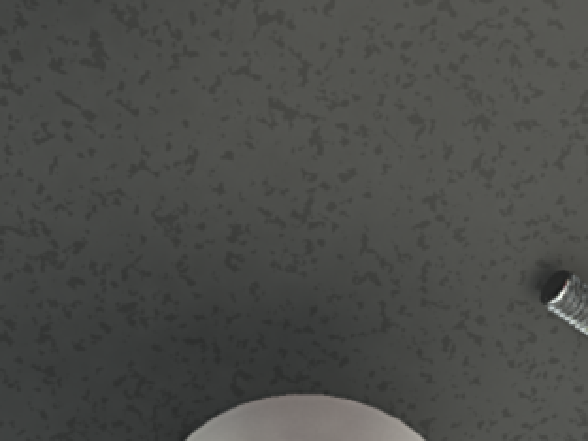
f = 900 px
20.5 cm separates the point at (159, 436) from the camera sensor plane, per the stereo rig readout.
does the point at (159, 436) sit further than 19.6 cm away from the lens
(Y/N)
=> Y
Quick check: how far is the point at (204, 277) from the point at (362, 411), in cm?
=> 4.5
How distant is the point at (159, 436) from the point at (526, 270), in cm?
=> 8.9
